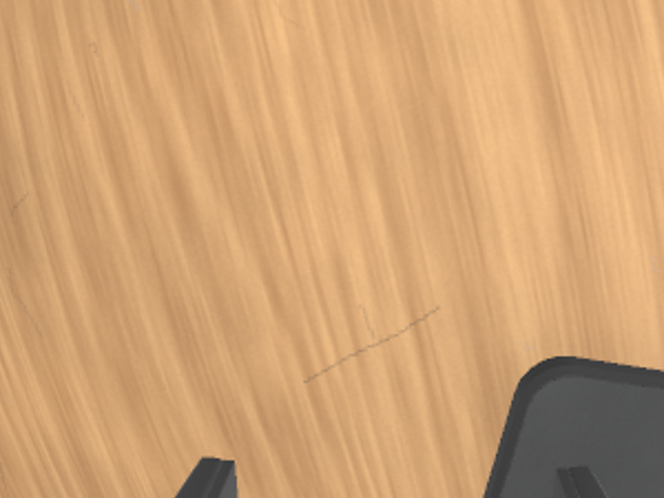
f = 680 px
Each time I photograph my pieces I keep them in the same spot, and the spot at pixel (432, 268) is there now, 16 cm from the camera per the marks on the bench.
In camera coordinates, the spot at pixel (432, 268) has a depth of 16 cm.
